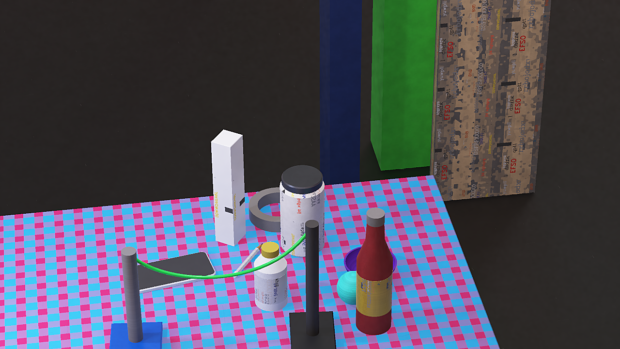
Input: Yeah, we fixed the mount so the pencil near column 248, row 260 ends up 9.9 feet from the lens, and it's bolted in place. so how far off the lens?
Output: 9.9 feet
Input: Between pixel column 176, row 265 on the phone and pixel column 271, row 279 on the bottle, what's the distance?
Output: 0.7 feet
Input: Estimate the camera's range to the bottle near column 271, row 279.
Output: 9.4 feet
